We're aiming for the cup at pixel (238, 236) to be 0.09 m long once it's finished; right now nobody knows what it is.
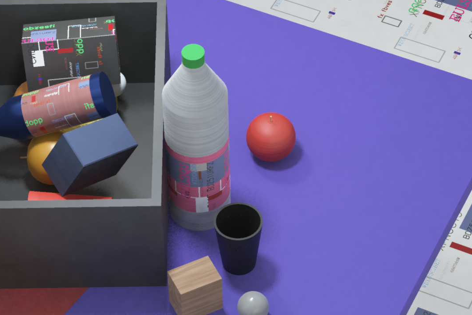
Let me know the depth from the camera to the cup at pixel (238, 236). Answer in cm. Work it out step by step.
Real size: about 10.0 cm
Edge pixels: (229, 272), (241, 202)
Size in the image = sqrt((241 - 229)^2 + (272 - 202)^2) = 71 px
Focal length: about 1840 px
Distance from the camera = focal length * real size / size in the image = 1840 * 10.0 / 71 = 259.2 cm
